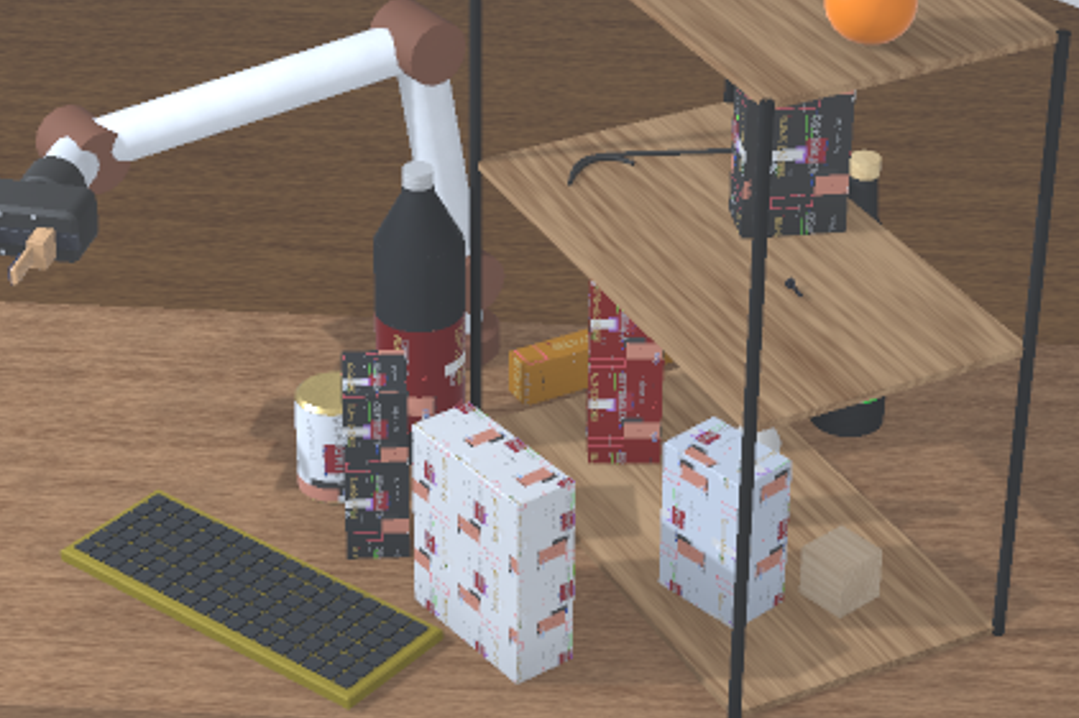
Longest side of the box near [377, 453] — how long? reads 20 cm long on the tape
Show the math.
Real span ≈ 20.0 cm, as given
Answer: 20.0 cm
